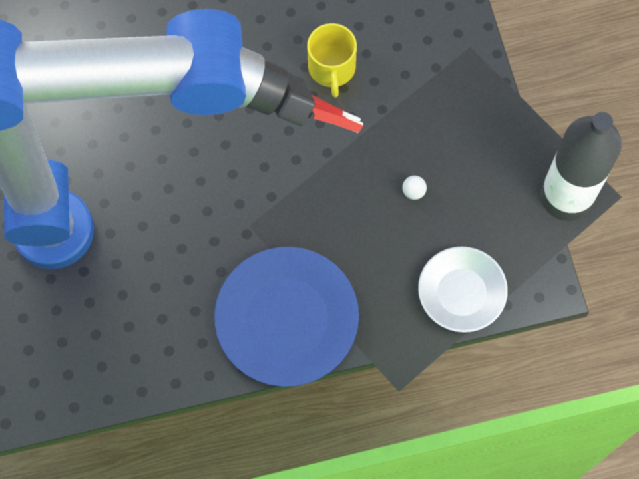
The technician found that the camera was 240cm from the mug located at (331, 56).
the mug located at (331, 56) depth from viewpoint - 240cm
